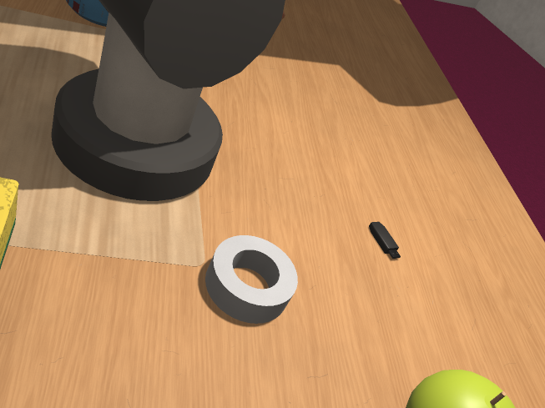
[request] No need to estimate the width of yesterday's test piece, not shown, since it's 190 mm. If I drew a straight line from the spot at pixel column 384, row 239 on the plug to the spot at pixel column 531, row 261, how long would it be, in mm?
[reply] About 155 mm, straight-line.
